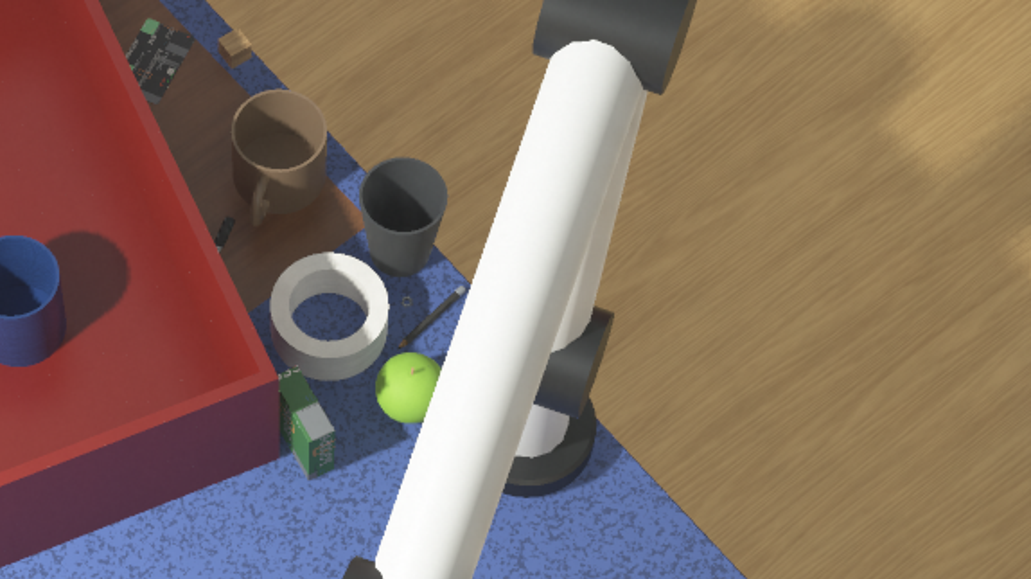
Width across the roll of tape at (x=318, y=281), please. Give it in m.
about 0.11 m

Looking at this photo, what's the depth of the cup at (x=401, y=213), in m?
about 3.05 m

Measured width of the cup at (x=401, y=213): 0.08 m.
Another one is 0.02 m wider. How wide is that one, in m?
0.1 m

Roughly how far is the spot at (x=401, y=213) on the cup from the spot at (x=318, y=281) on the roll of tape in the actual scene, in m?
about 0.12 m

